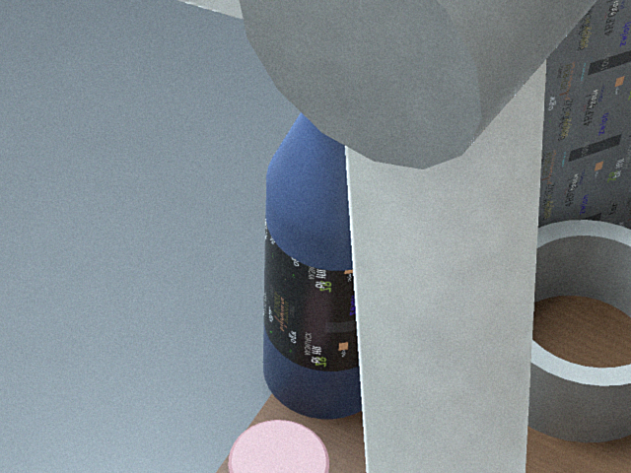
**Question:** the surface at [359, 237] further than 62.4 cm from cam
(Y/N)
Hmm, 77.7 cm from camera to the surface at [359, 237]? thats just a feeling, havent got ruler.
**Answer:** N

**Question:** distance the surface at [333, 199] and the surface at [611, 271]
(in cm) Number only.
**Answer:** 20.2

